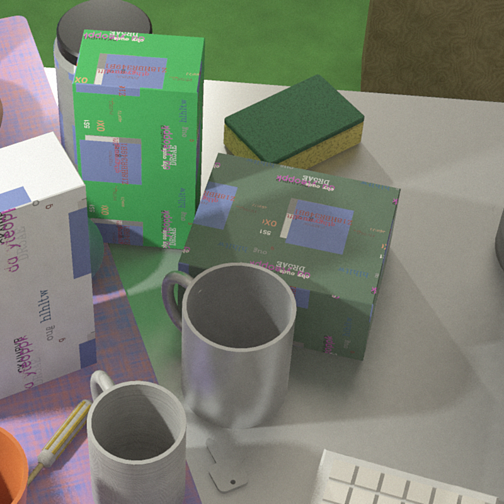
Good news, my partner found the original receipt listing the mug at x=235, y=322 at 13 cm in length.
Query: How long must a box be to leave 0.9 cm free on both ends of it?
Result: That would be 14.8 cm.
